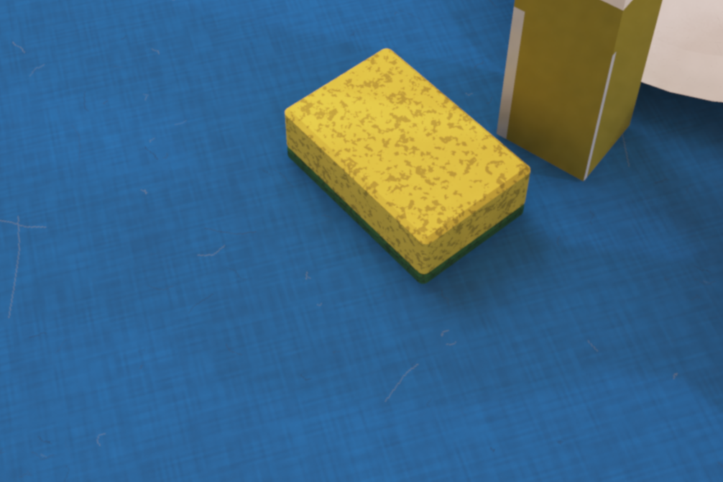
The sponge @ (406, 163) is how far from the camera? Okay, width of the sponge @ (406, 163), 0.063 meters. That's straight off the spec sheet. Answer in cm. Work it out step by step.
True size = 6.3 cm (given)
Endpoints: (350, 217), (457, 106)
Size in the image = √((457 − 350)² + (217 − 106)²) = 154 px
Focal length ≈ 1260 px
Distance = focal length × true size ÷ size in the image = 1260 × 6.3 ÷ 154 = 51.5 cm
